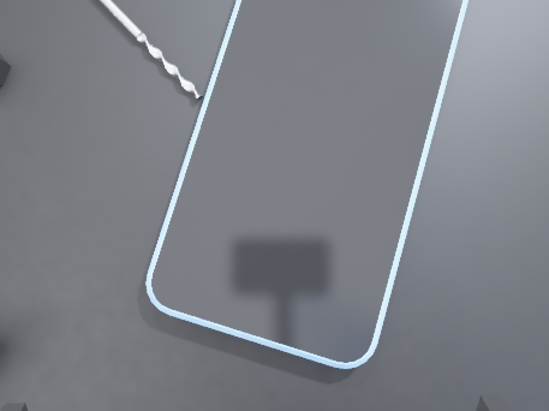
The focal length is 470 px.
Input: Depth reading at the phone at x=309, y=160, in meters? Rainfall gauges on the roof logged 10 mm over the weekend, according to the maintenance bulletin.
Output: 0.145 m or so.
